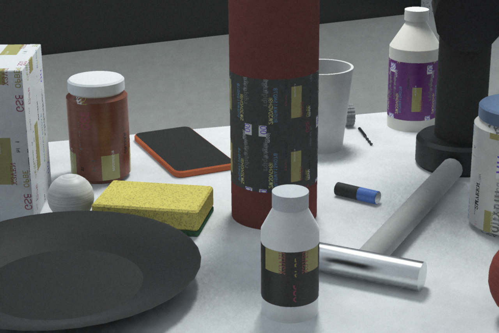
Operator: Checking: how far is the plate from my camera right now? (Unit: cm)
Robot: approx. 97 cm
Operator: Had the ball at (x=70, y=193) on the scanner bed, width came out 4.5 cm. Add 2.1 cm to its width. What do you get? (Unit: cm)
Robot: 6.6 cm
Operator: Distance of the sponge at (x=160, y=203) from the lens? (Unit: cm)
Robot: approx. 104.7 cm
